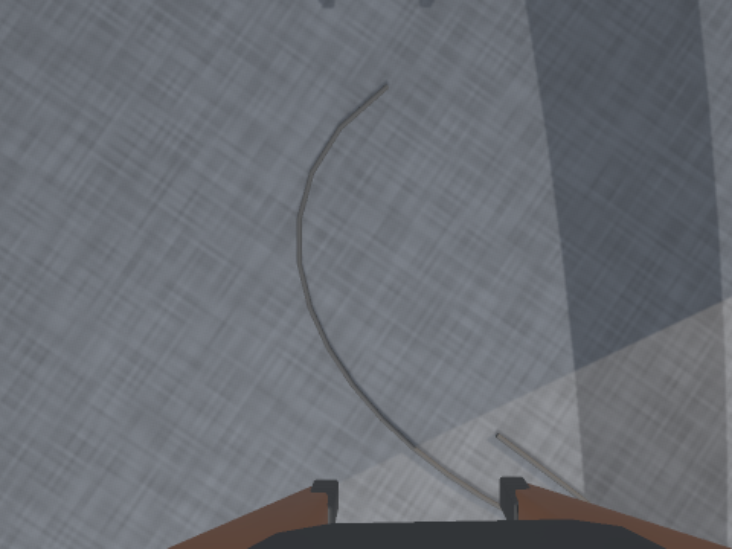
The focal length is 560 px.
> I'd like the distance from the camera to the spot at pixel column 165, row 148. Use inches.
13.2
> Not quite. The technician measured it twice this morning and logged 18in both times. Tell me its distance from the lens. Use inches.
18
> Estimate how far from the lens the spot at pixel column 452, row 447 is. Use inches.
17.7
